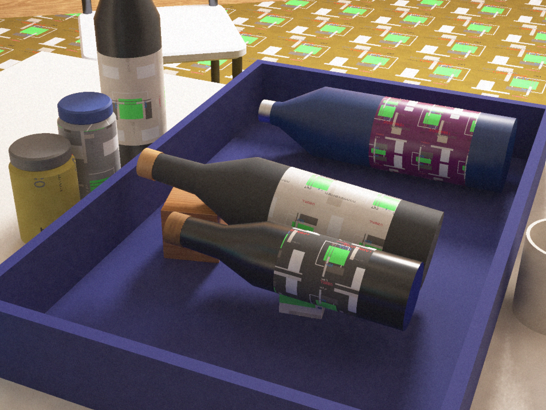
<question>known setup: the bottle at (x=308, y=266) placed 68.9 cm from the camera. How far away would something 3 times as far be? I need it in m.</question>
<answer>2.067 metres</answer>
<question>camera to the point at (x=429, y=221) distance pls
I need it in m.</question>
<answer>0.736 metres</answer>
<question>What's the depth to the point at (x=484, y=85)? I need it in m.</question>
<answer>3.198 metres</answer>
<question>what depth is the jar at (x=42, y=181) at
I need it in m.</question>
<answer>0.816 metres</answer>
